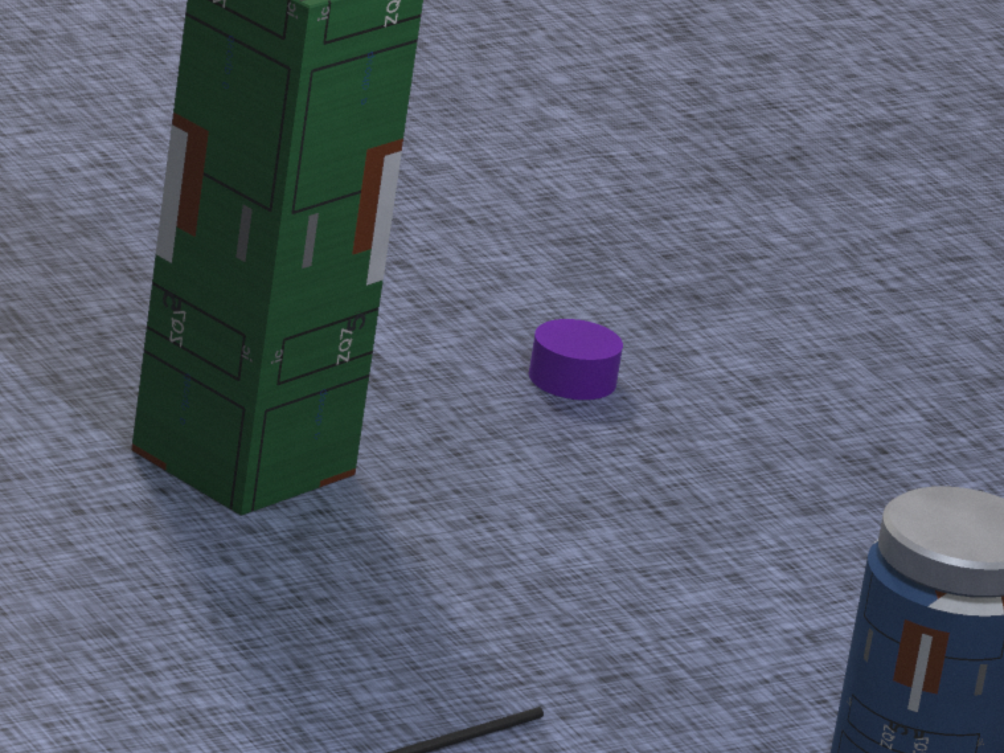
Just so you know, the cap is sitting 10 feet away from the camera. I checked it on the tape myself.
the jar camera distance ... 9 feet
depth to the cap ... 10 feet
